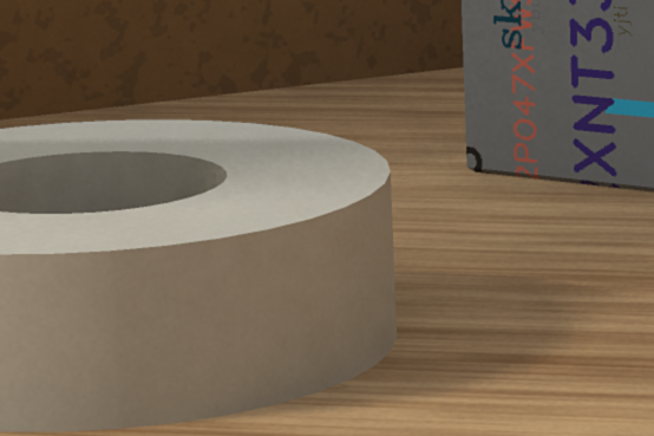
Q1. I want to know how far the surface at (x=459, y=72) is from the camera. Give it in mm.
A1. 548

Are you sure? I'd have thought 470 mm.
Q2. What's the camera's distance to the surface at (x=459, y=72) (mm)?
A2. 548

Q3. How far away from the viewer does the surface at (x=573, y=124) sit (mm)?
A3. 464

